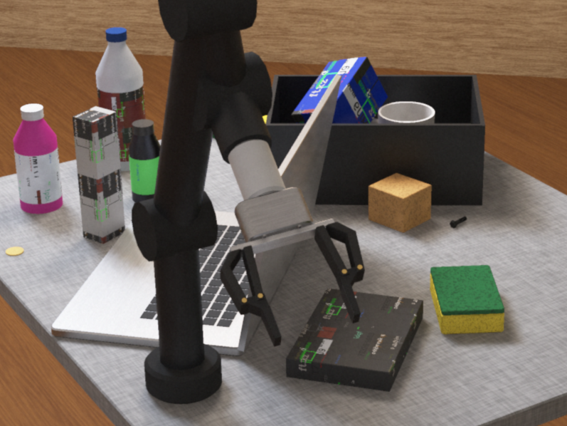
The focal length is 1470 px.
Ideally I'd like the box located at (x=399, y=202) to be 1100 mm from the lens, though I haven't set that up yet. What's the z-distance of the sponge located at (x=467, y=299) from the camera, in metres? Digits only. 1.74
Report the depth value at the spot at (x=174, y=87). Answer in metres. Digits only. 1.41
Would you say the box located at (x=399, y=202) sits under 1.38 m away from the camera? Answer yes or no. no
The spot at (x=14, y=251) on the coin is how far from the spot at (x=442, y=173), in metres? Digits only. 0.59
